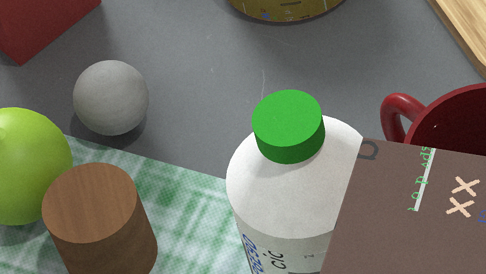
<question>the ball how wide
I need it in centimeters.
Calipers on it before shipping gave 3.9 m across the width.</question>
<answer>It looks closer to 3.9 cm, so I'd double-check that 3.9 m.</answer>
